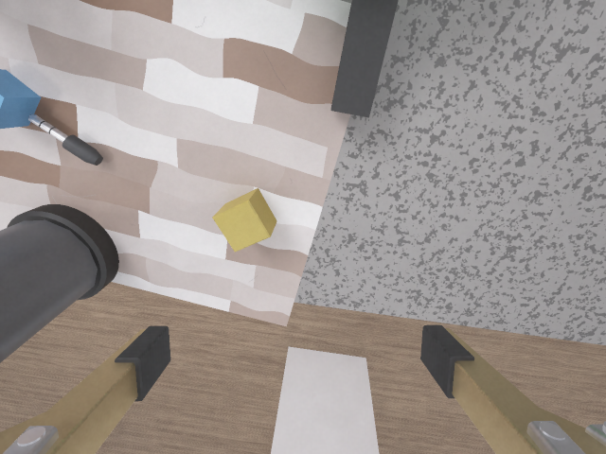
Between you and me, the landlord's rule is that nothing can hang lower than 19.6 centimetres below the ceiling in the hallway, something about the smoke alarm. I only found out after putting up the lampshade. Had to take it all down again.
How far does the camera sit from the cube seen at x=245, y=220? 21.1 centimetres, roughly.
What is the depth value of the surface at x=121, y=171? Roughly 23.8 centimetres from the viewpoint.
